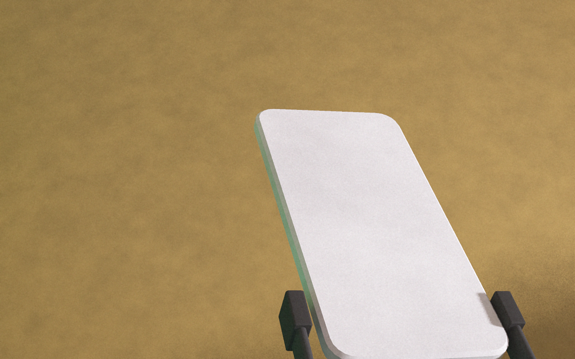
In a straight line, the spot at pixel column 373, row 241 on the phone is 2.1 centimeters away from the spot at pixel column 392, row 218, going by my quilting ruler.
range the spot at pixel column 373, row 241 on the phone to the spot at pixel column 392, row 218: 2.1 centimeters
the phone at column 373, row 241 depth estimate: 39.1 centimeters
